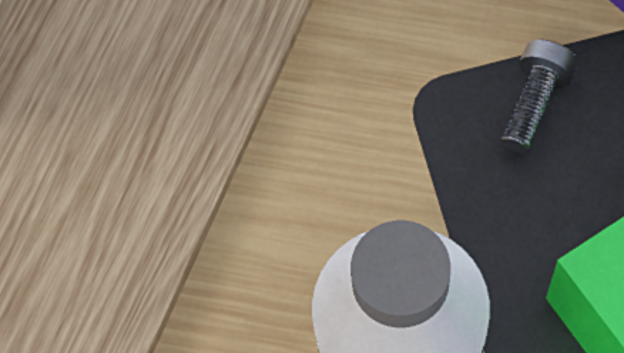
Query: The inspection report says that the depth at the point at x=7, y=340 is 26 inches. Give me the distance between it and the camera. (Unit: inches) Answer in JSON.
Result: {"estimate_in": 26}
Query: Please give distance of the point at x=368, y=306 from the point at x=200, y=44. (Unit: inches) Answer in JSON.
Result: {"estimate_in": 9.7}
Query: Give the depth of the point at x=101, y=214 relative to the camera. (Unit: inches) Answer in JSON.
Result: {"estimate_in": 26.8}
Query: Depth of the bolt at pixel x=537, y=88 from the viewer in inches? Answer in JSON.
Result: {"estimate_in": 26.9}
